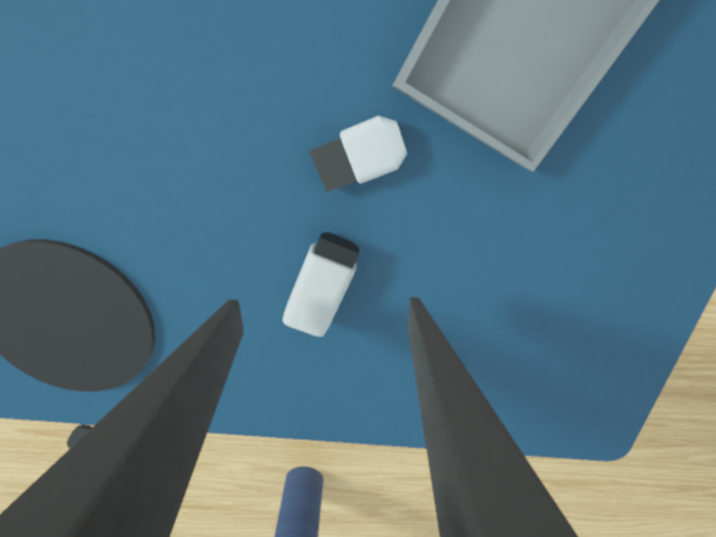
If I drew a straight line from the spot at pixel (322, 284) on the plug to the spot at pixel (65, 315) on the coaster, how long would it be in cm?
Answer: 14.7cm
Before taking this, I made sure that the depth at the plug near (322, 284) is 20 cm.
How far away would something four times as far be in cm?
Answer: 80cm
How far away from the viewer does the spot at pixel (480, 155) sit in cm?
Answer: 19.1cm
